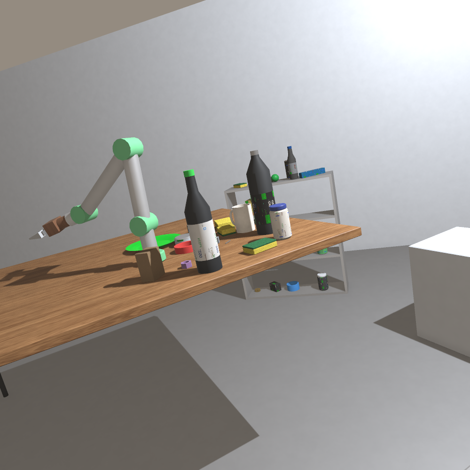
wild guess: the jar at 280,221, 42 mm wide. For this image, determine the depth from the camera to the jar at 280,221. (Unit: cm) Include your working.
True size ≈ 6.1 cm
Edges: (271, 223), (289, 220)
Size in the image = √((289 - 271)² + (223 - 220)²) = 18 px
Focal length ≈ 390 px
Distance from the camera = focal length × true size / size in the image = 390 × 6.1 / 18 = 132.2 cm
